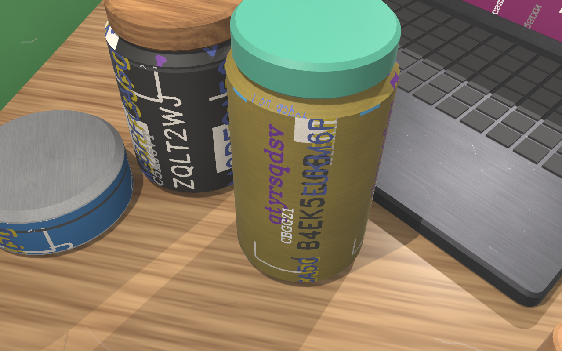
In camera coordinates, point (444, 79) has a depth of 368 mm.
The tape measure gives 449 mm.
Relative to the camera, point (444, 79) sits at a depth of 449 mm.
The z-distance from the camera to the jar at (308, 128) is 226 mm.
